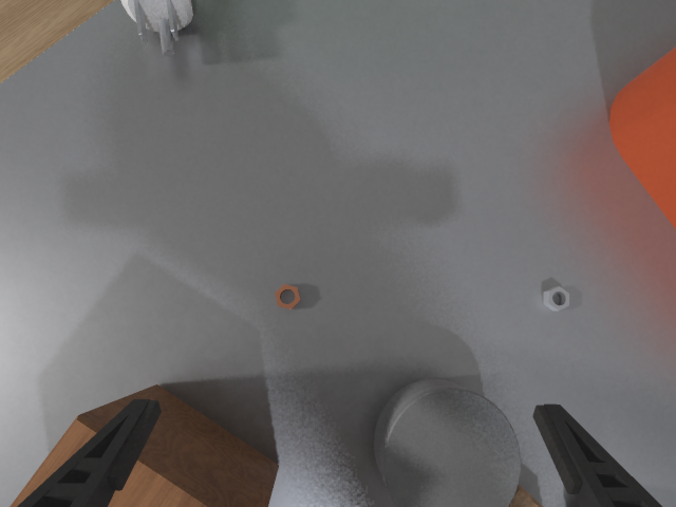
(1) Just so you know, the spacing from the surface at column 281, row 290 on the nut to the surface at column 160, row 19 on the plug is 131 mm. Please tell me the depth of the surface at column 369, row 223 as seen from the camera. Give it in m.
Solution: 0.194 metres.
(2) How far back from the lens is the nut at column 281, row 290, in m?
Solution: The camera is 0.182 metres from the nut at column 281, row 290.
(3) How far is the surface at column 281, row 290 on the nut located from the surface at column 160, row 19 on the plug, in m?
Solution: It comes to 0.131 metres.
